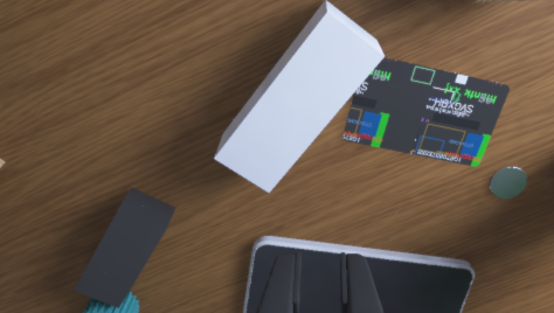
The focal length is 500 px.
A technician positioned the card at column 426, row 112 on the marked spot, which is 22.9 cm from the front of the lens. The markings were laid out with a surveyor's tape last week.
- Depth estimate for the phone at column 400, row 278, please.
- 26.8 cm
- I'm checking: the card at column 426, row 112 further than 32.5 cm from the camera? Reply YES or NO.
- NO
